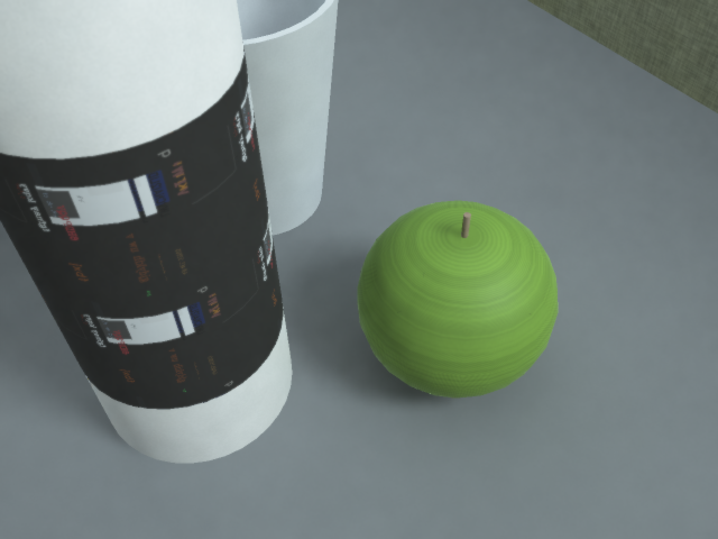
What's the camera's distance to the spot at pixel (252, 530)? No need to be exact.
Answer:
about 0.26 meters
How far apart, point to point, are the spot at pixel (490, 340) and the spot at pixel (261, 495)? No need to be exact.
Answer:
about 0.1 meters
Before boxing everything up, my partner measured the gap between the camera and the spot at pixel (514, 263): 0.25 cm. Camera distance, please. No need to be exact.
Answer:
Roughly 0.25 meters. The 0.25 cm figure must have the wrong number or unit.
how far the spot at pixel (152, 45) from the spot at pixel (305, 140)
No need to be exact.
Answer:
about 0.16 meters
